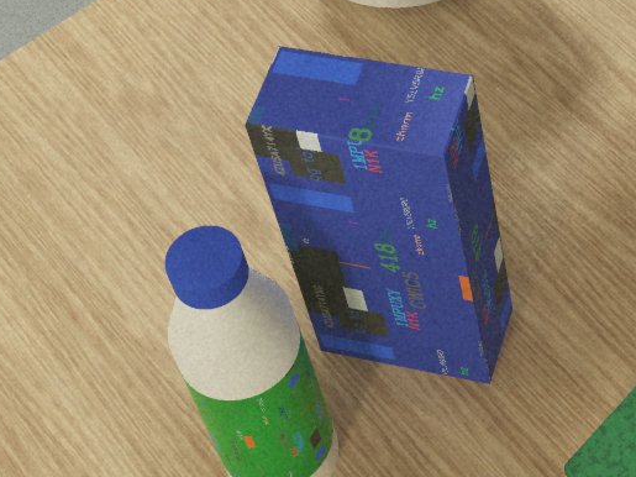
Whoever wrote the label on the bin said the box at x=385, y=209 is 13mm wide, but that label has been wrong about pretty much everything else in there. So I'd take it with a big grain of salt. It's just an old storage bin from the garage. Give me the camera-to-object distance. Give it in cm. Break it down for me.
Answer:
Physical span: about 9.0 cm
Opposite edges: (282, 232), (492, 196)
Span in pixels = sqrt((492 - 282)^2 + (232 - 196)^2) = 213 px
Focal length: about 1810 px
Depth = focal length * physical span / span in pixels = 1810 * 9.0 / 213 = 76.5 cm
